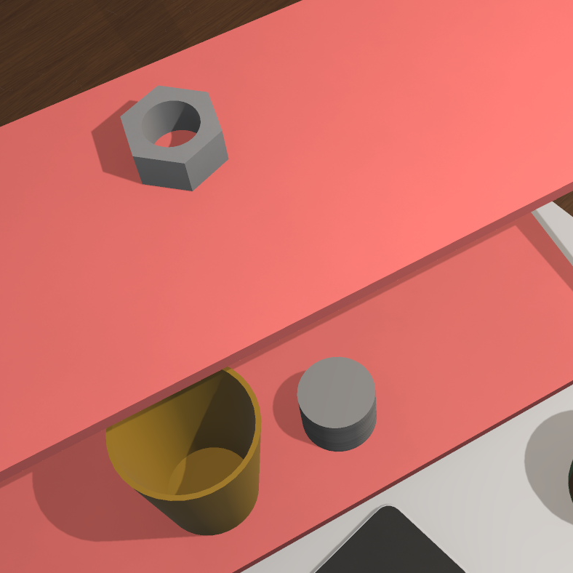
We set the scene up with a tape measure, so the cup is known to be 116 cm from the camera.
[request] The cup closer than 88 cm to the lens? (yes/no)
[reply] no
